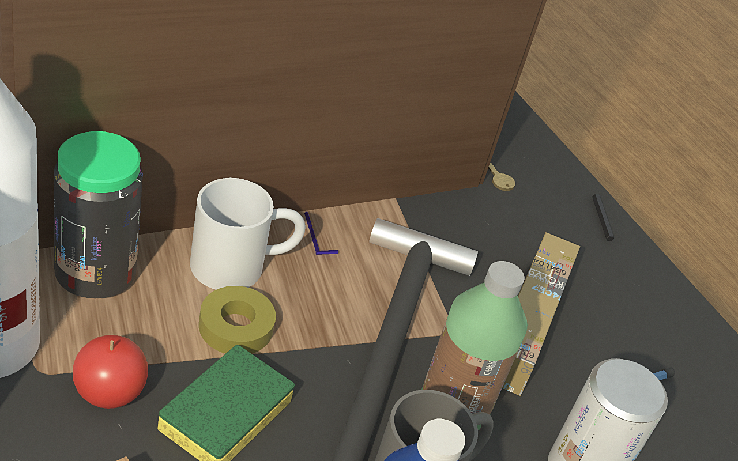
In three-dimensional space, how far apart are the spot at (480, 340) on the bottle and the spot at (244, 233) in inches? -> roughly 9.7 in
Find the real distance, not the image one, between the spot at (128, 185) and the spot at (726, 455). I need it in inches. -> roughly 23.7 in
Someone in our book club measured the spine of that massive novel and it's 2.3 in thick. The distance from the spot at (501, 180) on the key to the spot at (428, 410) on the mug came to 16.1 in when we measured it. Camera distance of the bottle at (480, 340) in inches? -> roughly 32.6 in
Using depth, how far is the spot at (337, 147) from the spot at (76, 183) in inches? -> roughly 10.7 in
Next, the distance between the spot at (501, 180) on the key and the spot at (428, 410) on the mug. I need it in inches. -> 16.1 in
